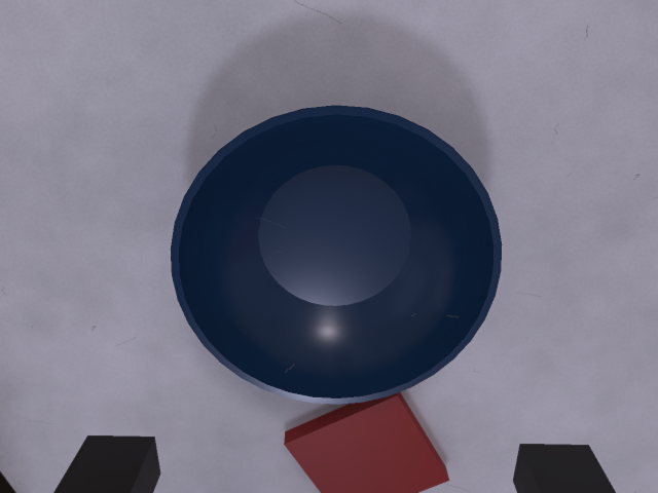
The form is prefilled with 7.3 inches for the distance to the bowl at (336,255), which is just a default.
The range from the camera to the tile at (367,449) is 10.7 inches.
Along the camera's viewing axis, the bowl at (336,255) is 9.2 inches out.
